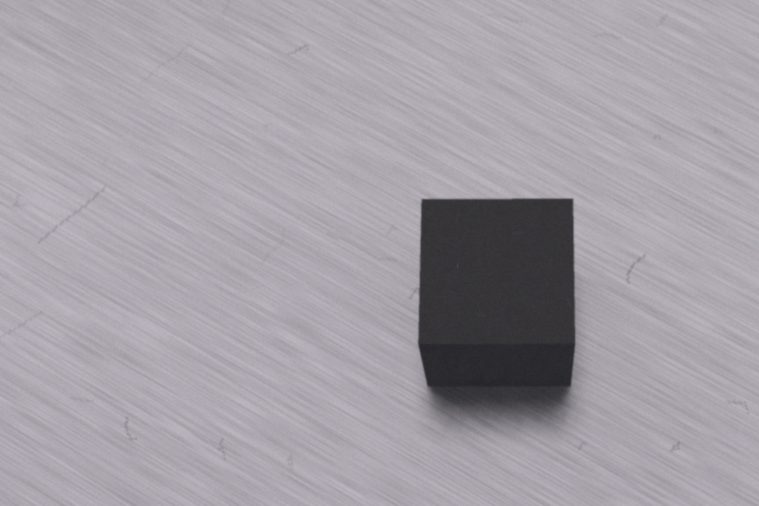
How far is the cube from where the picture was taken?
It's about 34.7 centimeters away.
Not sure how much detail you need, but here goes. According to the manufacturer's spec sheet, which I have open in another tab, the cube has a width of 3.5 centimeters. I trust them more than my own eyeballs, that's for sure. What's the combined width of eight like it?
Going by the figure you gave, it's 28 centimeters.
